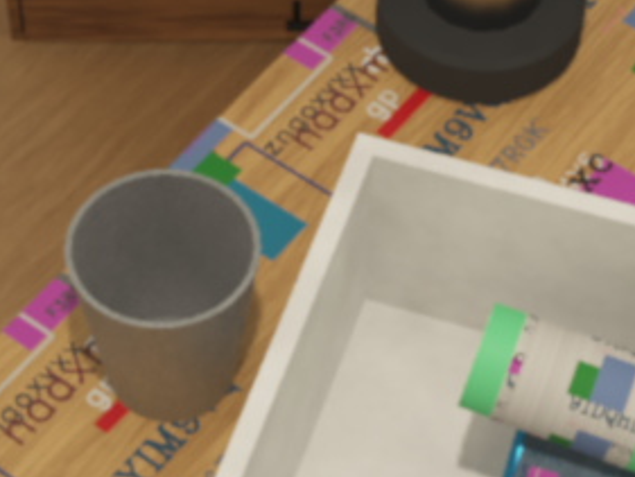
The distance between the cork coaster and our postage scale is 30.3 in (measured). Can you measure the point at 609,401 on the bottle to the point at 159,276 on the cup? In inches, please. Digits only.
9.9

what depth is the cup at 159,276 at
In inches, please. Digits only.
45.7

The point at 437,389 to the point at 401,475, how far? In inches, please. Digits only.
2.1

